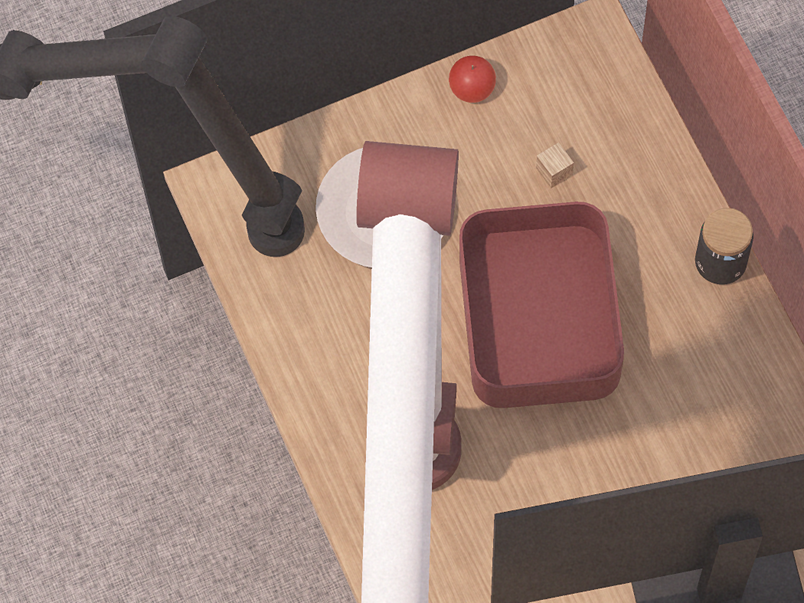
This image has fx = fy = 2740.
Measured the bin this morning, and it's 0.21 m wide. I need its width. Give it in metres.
0.21 metres
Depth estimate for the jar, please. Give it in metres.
3.69 metres from the camera.
